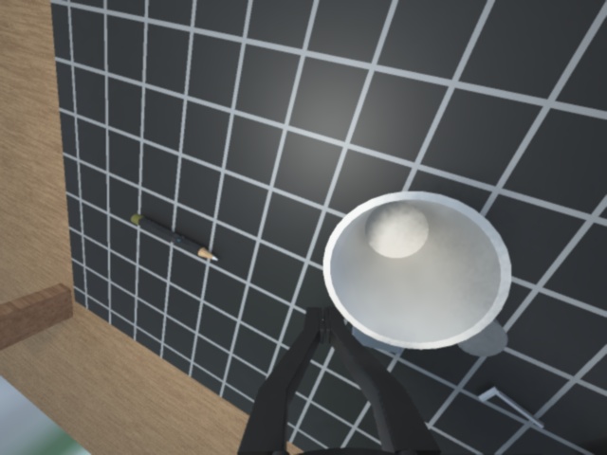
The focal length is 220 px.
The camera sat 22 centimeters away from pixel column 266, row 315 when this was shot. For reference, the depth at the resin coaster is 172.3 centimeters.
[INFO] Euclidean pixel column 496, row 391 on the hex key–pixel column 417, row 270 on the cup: 11.8 centimeters.
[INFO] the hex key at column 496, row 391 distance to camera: 16.1 centimeters.
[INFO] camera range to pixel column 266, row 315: 22 centimeters.
